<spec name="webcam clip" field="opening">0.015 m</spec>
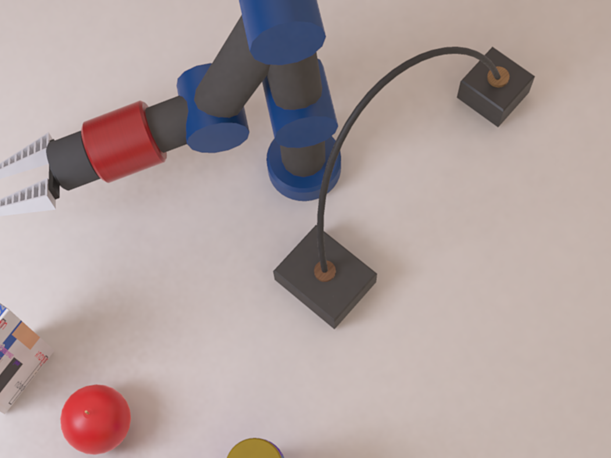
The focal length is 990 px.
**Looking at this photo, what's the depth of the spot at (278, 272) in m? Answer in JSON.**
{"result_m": 1.154}

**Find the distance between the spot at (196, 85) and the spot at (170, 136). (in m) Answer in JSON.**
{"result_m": 0.063}

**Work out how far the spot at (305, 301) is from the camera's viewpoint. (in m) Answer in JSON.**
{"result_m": 1.159}

